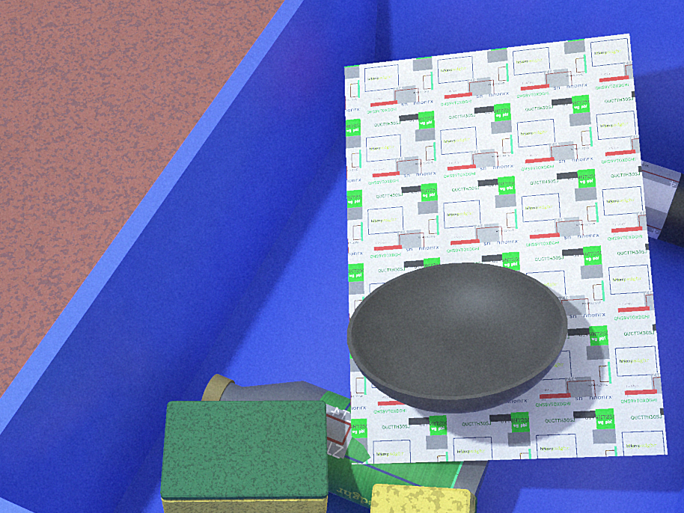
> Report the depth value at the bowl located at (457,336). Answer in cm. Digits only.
73.5
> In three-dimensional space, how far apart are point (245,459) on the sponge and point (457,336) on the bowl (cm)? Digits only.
16.6
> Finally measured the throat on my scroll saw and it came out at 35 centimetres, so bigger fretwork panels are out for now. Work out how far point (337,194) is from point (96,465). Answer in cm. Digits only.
35
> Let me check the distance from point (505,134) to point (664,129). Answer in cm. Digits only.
24.7
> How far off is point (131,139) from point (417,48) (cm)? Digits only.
102.5
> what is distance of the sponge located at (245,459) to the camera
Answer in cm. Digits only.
69.6
